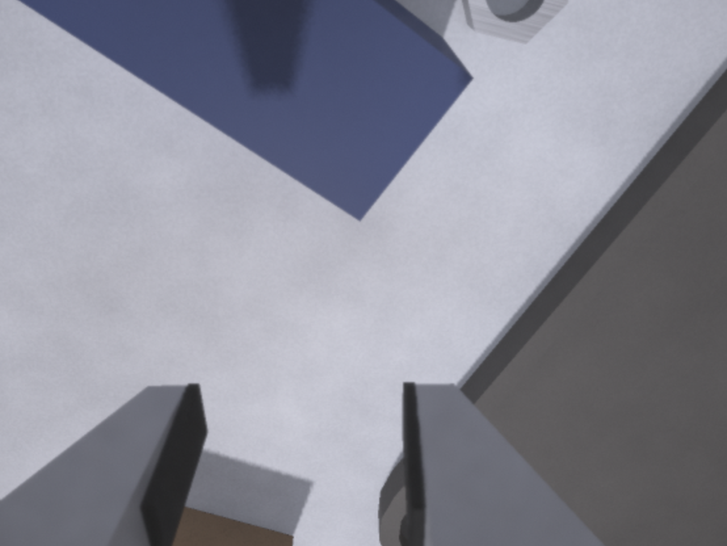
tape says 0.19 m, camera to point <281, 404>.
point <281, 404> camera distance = 0.19 m
